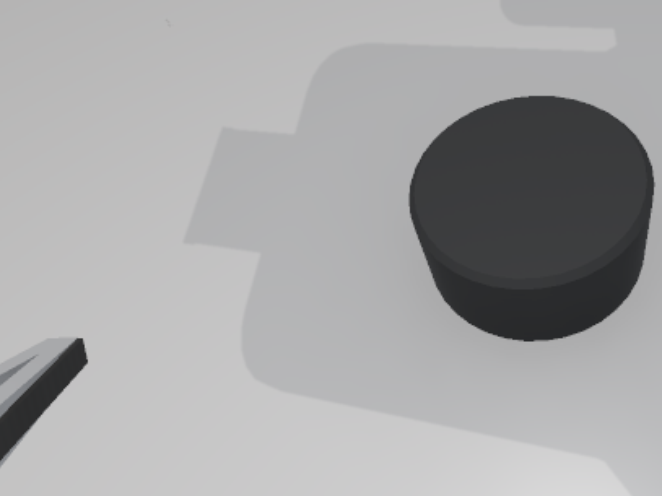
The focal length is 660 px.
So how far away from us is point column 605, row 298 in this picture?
It's 121 millimetres away.

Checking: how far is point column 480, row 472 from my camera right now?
Estimated at 122 millimetres.

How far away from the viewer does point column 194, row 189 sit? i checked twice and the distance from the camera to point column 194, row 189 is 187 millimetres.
You said it's 187 millimetres.

